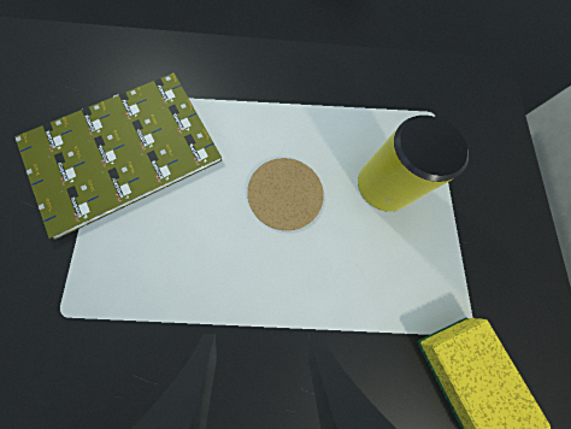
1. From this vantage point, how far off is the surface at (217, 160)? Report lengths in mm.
384 millimeters
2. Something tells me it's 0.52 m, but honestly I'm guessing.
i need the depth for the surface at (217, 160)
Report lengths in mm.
384 millimeters
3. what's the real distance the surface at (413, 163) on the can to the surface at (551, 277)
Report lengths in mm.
260 millimeters
